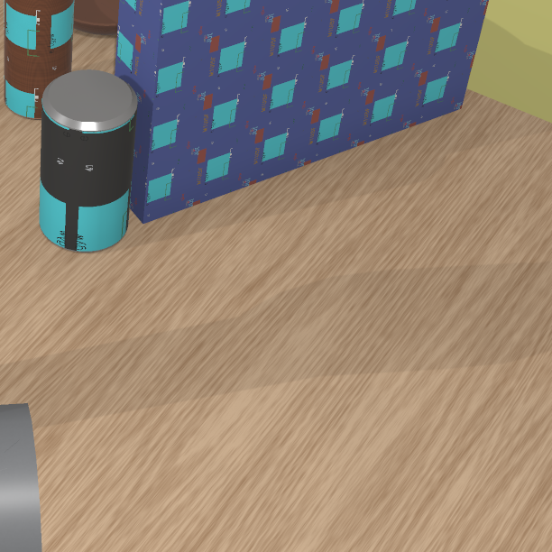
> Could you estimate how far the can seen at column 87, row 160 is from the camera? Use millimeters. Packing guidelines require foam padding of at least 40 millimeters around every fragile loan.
About 1156 mm.
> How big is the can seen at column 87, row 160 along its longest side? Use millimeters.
About 132 mm.
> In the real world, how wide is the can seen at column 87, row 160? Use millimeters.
About 64 mm.
